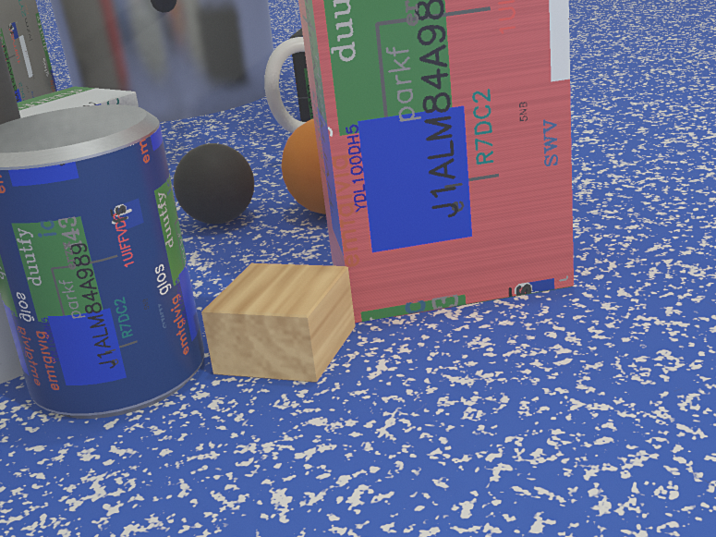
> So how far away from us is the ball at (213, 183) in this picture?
around 53.5 centimeters
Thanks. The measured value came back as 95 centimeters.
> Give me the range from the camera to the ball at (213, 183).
95 centimeters
